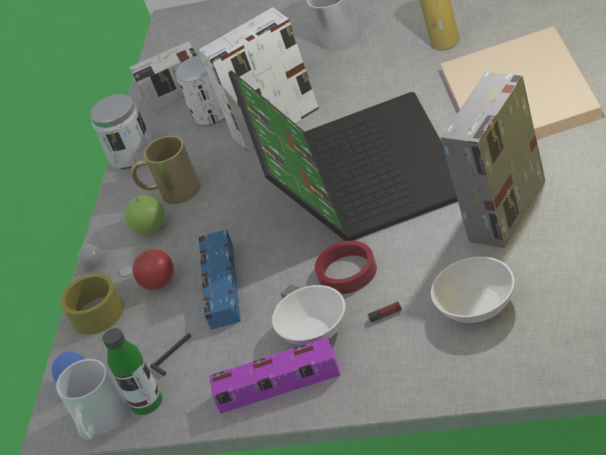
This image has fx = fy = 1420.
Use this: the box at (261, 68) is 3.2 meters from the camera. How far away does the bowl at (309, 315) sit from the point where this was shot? Approx. 2.8 meters.
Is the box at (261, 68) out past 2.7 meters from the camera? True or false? True.
